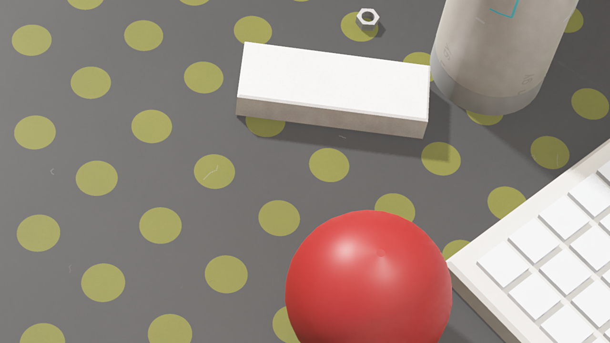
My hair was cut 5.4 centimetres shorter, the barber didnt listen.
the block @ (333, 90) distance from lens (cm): 62.9
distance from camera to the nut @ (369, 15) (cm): 67.3
